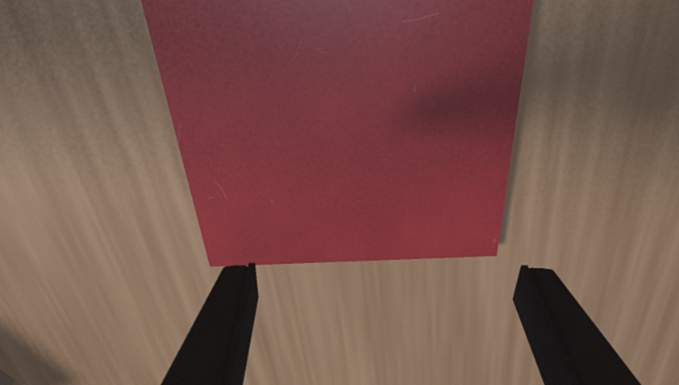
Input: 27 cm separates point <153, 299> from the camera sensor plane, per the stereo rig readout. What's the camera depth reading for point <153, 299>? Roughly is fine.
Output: 27 cm
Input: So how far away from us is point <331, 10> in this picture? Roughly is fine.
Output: 18 cm
